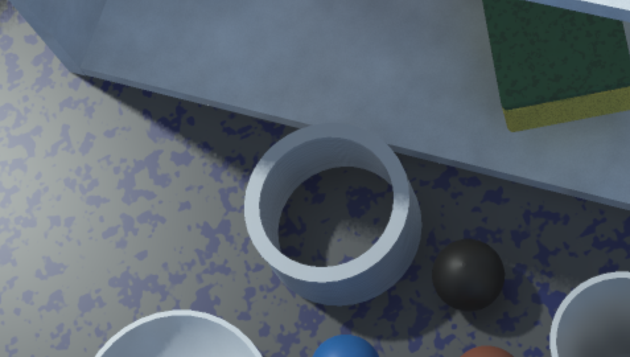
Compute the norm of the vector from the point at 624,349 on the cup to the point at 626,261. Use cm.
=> Approximately 5.4 centimetres.
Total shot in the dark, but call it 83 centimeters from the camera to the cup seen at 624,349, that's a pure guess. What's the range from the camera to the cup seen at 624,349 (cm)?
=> Depth: 88.9 centimetres.
